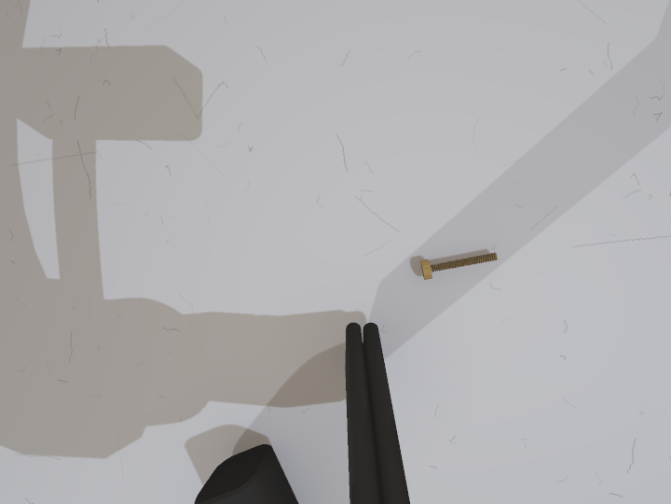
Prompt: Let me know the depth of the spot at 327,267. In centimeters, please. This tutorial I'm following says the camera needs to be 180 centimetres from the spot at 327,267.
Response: Roughly 15.7 centimetres.

